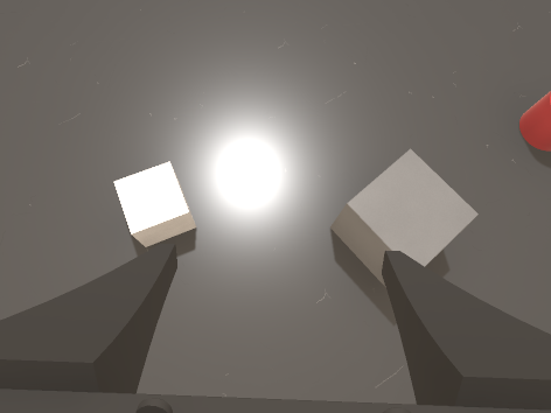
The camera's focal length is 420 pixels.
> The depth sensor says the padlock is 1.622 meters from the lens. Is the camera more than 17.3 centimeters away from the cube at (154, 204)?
Yes.
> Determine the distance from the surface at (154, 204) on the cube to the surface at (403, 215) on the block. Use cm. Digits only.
13.7
